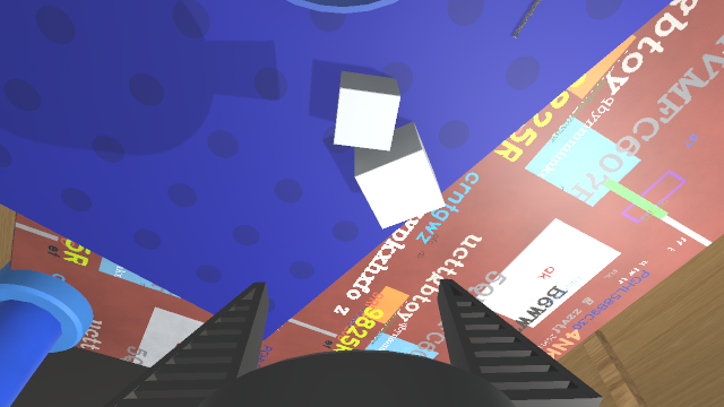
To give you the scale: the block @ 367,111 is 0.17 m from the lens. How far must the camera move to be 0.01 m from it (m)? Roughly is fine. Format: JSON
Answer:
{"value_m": 0.16}
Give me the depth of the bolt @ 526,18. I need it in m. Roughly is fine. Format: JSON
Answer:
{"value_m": 0.17}
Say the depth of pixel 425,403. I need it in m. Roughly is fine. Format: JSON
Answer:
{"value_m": 0.05}
